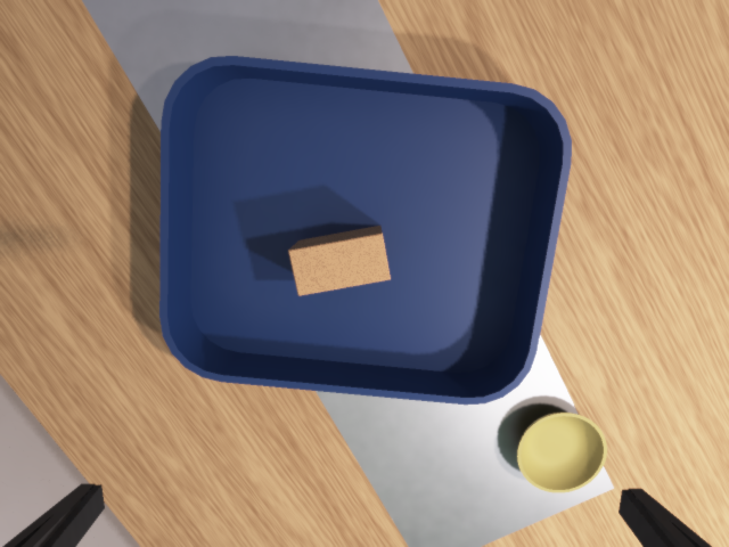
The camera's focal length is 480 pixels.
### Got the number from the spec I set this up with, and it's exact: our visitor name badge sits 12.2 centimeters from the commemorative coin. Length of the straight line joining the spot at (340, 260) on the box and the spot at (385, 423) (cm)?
18.1

